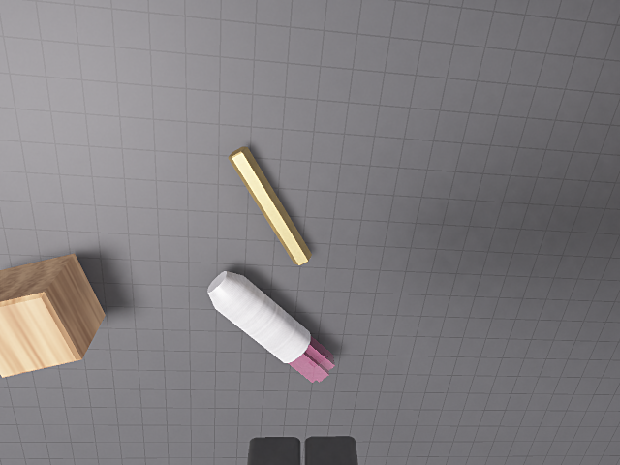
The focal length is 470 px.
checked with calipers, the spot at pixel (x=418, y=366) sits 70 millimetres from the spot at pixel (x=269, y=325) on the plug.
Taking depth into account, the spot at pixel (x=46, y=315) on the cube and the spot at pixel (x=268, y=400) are 95 millimetres apart.
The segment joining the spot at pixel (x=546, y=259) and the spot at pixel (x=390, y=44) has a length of 100 millimetres.
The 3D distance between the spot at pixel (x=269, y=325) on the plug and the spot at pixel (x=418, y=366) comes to 70 millimetres.
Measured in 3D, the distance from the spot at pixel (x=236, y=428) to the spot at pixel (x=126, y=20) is 160 millimetres.
